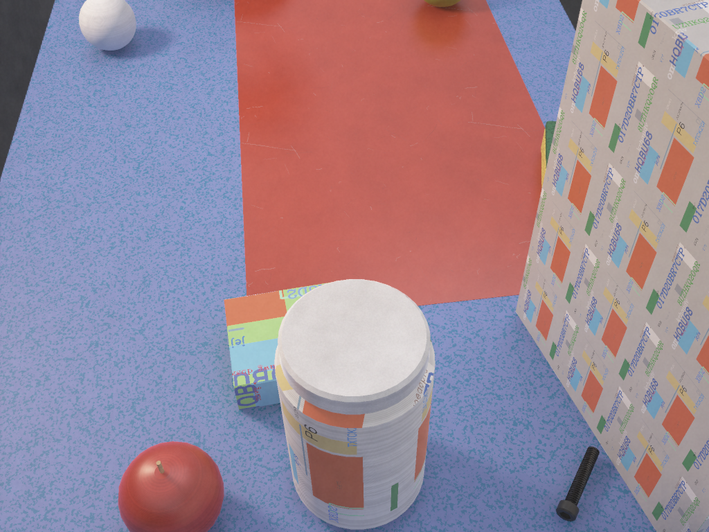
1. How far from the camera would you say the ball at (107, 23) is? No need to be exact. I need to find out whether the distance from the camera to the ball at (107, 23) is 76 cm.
Roughly 78 cm from the viewpoint.
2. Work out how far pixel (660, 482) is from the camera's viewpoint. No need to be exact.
45 cm.
